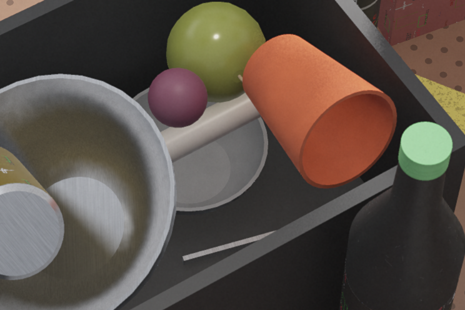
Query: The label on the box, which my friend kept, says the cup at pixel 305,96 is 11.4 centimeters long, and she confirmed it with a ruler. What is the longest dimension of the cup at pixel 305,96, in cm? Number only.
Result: 11.4
